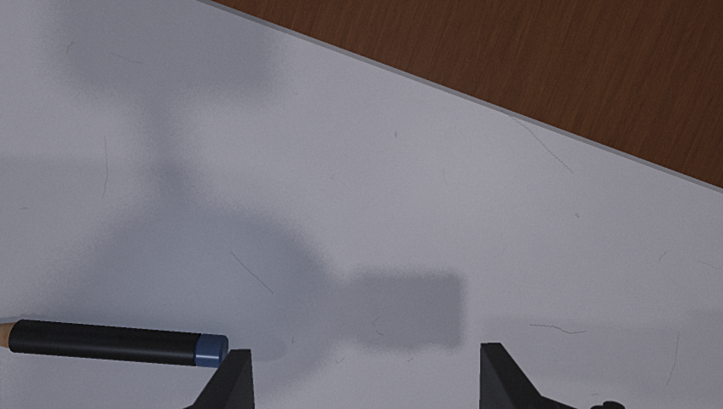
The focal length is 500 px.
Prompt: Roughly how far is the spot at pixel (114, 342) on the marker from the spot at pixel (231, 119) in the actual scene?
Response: approx. 9.2 cm

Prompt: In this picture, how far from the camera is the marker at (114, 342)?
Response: approx. 18.4 cm

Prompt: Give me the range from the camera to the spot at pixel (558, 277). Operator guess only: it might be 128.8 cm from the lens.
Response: approx. 19.6 cm

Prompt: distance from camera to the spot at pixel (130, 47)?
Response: approx. 17.8 cm

